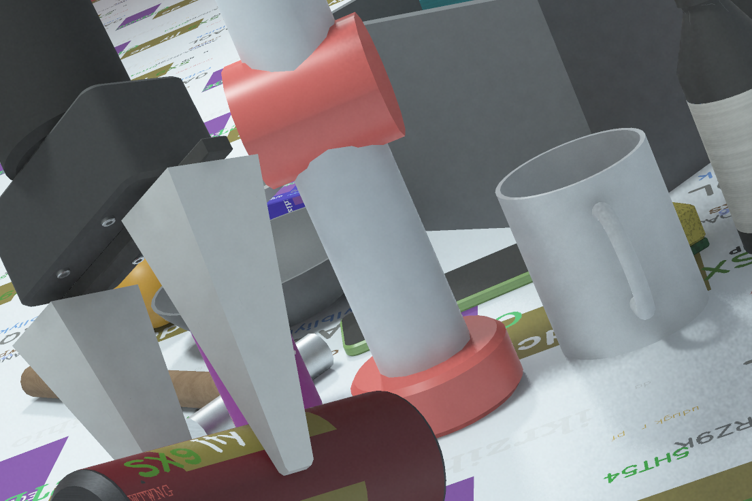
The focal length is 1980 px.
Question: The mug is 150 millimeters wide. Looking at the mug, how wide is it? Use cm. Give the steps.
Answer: Actual size = 15.0 cm, as given
There's nothing to calculate: the width is 15.0 cm.
